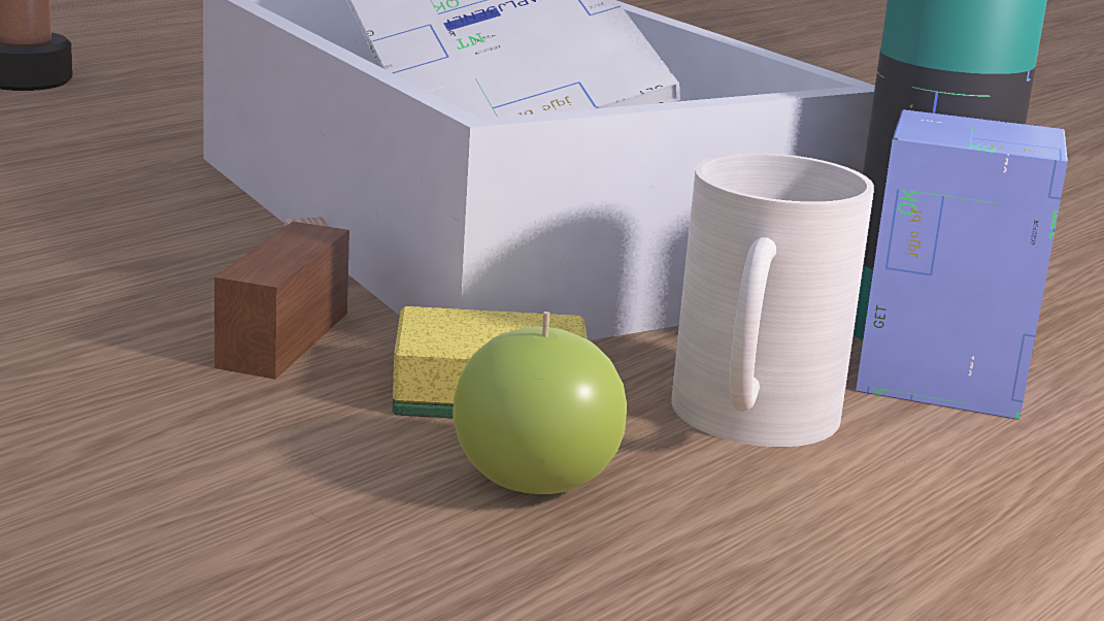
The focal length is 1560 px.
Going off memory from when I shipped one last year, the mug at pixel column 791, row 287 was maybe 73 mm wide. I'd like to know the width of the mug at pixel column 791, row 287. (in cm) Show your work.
Depth ≈ 70.1 cm
Endpoints: (683, 287), (856, 312)
Span in the image = √((856 − 683)² + (312 − 287)²) = 175 px
Real span = depth × span in the image / focal length = 70.1 × 175 / 1560 = 7.9 cm
